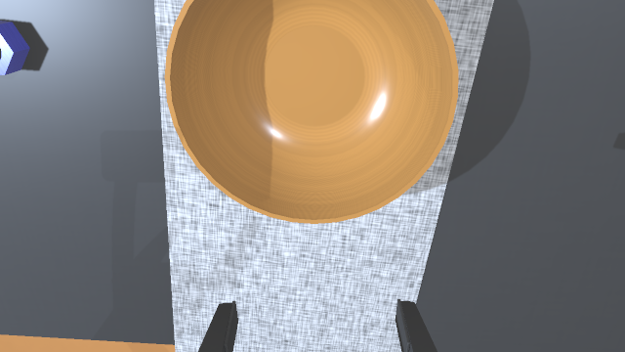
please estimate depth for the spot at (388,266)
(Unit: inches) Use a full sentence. The spot at (388,266) is at a depth of 14.1 inches.
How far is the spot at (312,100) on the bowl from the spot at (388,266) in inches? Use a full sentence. As the crow flies, the spot at (312,100) on the bowl to the spot at (388,266) is 6 inches.
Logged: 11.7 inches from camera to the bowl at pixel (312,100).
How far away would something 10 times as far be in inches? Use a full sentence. That comes to 117 inches.
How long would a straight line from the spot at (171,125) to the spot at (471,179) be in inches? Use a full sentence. In the real scene, the spot at (171,125) and the spot at (471,179) are separated by 8.7 inches, point to point.
